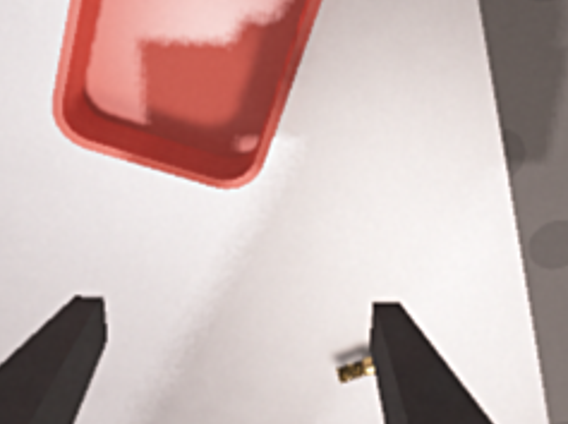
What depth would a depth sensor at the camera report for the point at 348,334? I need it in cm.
about 26.1cm
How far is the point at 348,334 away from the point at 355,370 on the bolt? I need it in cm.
about 1.5cm
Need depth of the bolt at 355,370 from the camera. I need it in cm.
about 25.9cm
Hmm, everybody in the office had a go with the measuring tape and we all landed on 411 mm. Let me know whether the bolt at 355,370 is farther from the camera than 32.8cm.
yep
